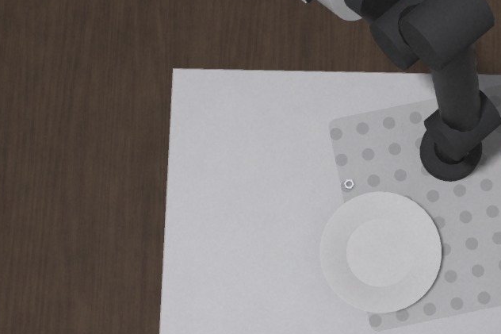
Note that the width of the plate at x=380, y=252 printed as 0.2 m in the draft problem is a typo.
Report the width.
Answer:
~0.17 m
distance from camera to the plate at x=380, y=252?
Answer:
~1.27 m
